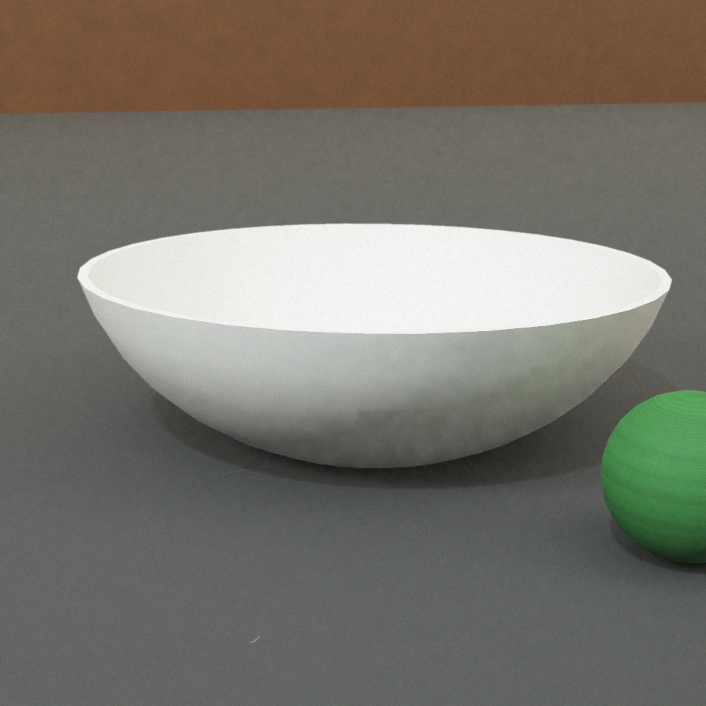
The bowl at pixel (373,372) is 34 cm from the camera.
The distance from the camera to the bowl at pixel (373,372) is 34 cm.
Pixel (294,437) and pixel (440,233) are 21 cm apart.
